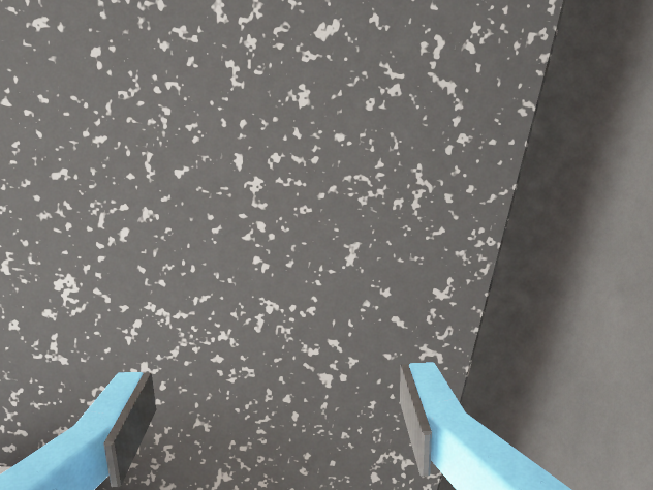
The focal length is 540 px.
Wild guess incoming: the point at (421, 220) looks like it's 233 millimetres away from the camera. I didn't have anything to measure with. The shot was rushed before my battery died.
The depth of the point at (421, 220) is 301 millimetres.
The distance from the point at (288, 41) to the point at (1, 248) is 196 millimetres.
